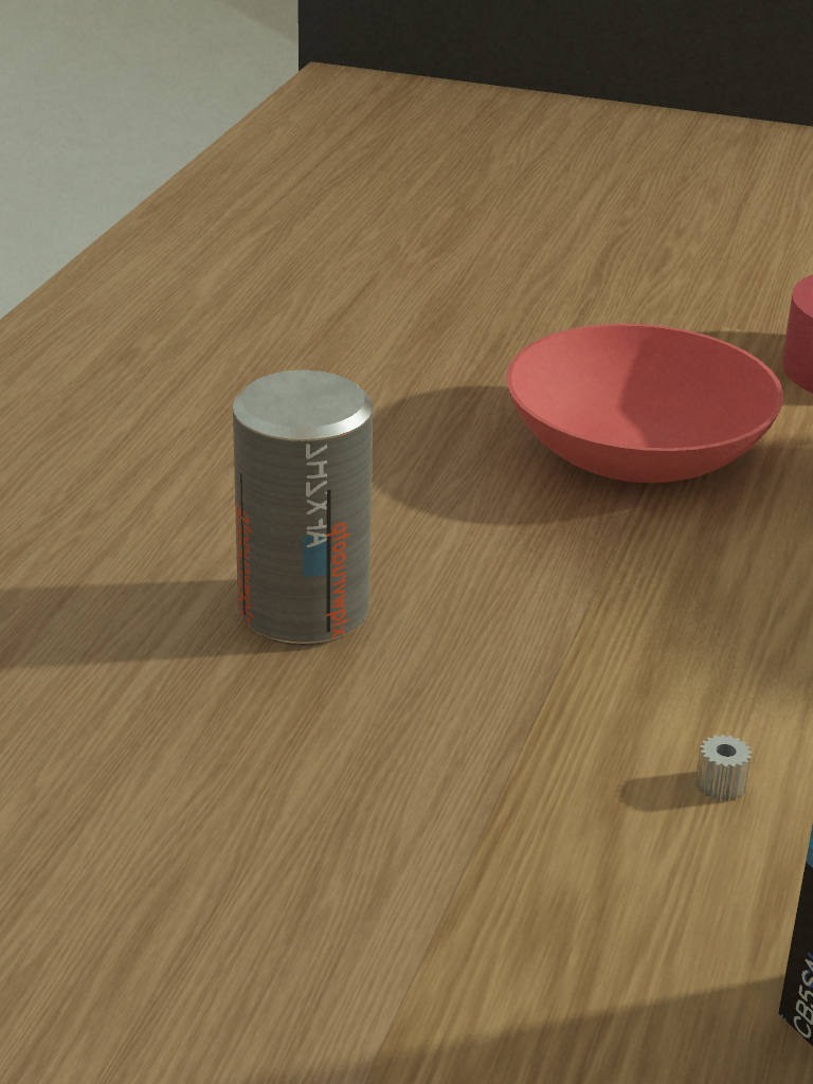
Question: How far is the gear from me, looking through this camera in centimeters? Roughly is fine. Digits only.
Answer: 83

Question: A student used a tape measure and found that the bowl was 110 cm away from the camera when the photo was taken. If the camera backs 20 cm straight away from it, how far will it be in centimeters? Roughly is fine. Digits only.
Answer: 130

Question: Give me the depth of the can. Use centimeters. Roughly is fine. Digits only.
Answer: 85

